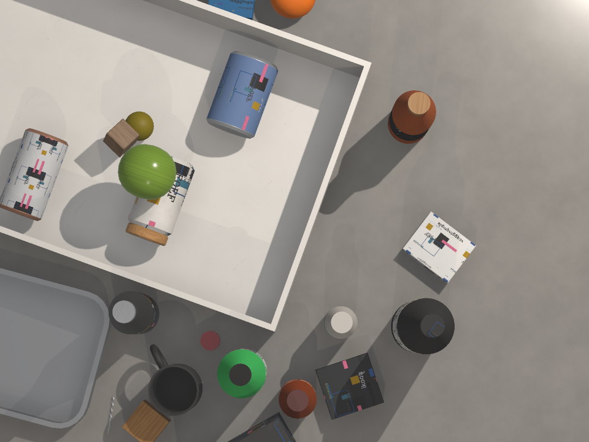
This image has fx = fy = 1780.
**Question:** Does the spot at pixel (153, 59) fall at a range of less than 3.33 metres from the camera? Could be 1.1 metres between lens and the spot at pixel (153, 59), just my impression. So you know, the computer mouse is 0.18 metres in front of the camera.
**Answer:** yep

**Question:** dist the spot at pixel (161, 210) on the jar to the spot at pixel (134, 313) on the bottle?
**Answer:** 0.22 metres

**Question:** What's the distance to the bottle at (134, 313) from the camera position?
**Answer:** 2.36 metres

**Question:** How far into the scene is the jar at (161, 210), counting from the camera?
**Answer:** 2.54 metres

